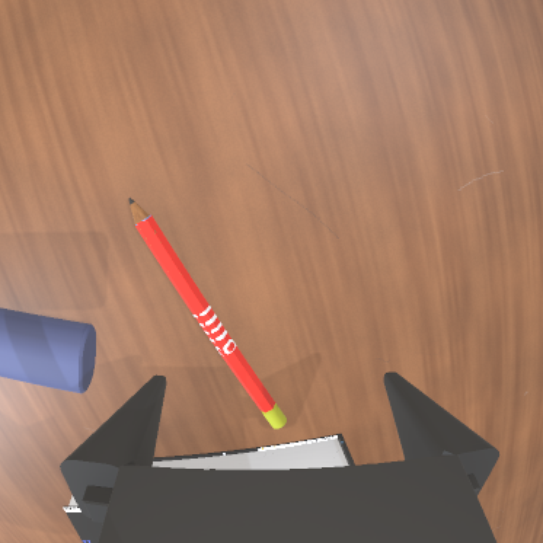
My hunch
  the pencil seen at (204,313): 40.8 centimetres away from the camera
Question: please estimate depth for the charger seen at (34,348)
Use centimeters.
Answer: About 14.2 centimetres.

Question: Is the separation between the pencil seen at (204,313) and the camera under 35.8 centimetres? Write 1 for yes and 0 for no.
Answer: 1

